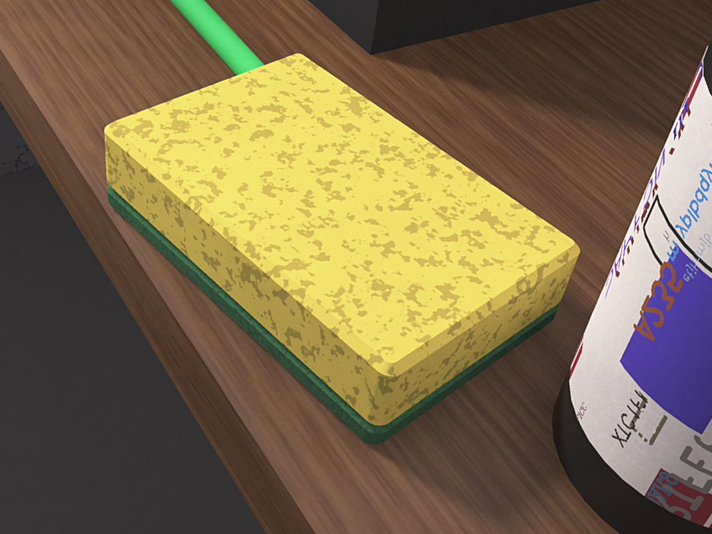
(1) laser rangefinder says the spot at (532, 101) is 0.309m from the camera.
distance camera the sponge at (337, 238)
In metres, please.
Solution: 0.211m
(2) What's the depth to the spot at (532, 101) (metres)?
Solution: 0.309m
